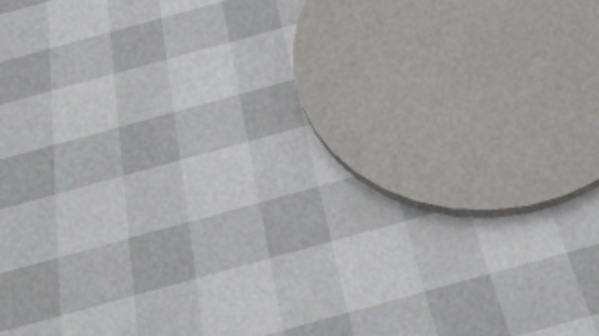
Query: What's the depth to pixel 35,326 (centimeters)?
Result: 17.1 centimetres
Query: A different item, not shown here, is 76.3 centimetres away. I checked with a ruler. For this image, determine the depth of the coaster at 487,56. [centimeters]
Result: 17.4 centimetres
